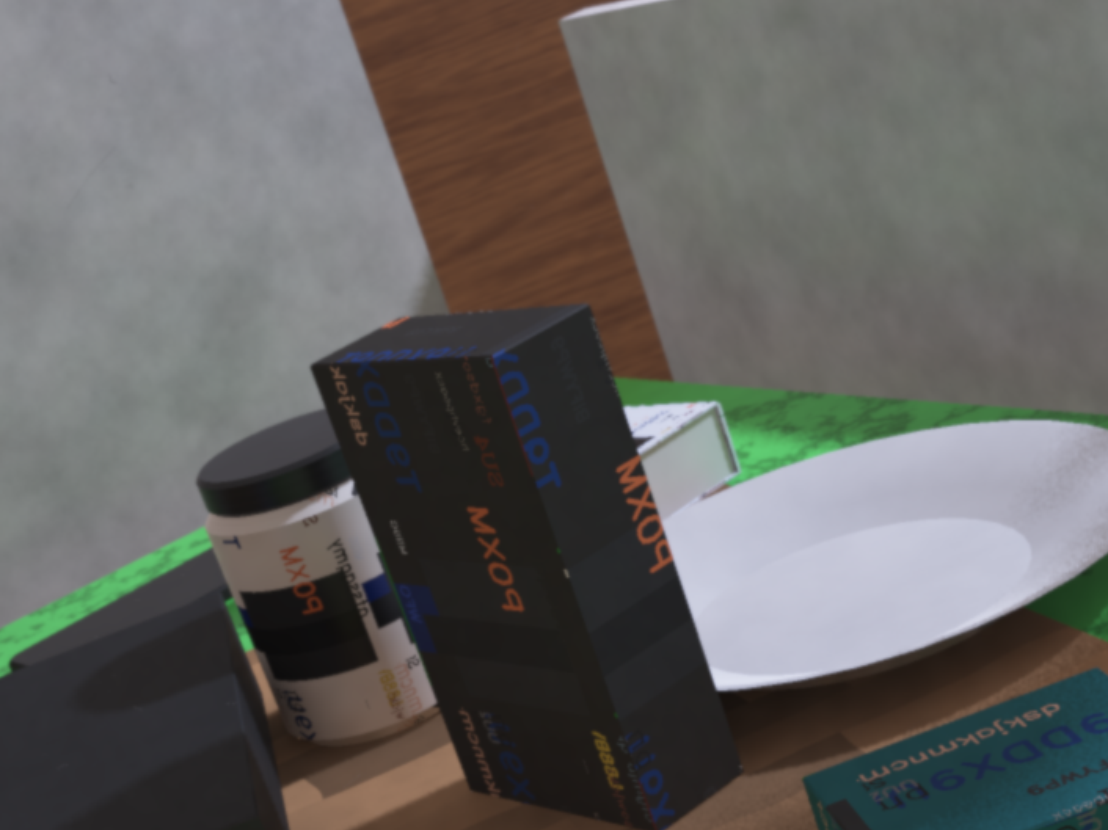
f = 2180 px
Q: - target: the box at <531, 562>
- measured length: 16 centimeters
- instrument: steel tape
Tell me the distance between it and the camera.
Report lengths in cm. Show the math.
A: Actual size ~ 16.0 cm (from the question)
Edges: (442, 314), (612, 822)
Size in pixels = sqrt((612 - 442)**2 + (822 - 314)**2) = 536 px
Distance = focal length * actual size / size in pixels = 2180 * 16.0 / 536 = 65.1 cm
